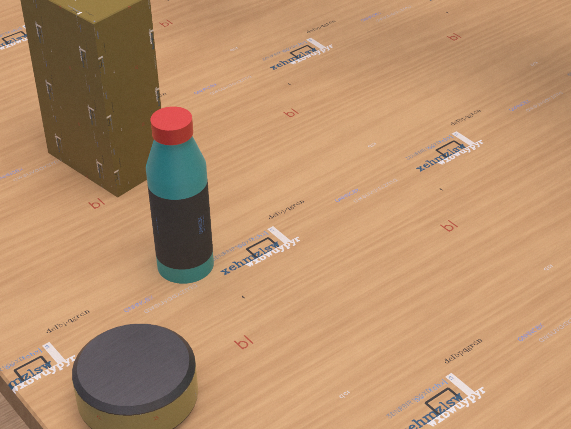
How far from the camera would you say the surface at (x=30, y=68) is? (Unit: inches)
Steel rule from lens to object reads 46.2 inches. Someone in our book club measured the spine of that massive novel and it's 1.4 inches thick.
46.2
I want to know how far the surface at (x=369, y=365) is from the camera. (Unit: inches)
33.9
